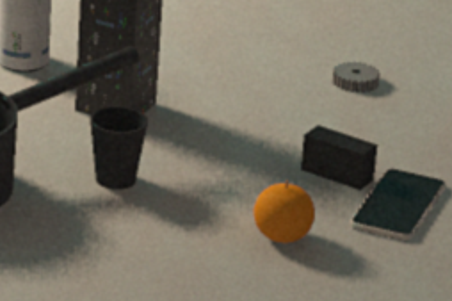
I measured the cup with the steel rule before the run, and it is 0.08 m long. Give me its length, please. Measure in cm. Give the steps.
Physical size ≈ 8.0 cm, as given
There's nothing to calculate: the length is 8.0 cm.
